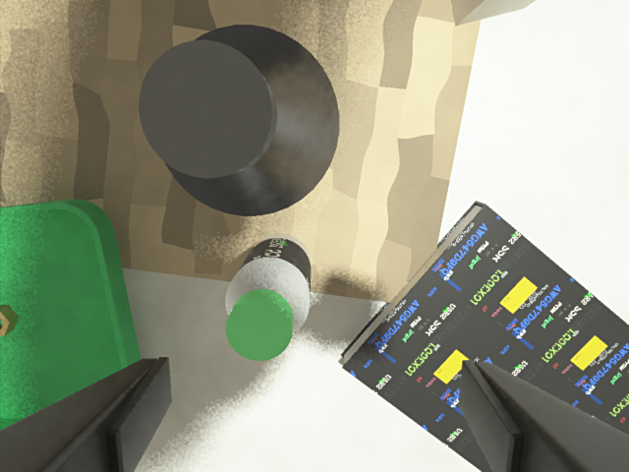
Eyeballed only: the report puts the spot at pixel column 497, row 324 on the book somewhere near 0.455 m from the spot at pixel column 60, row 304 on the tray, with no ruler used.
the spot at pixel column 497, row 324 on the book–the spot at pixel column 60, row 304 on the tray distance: 0.305 m
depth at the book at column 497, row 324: 0.296 m
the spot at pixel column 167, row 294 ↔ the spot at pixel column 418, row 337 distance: 0.179 m
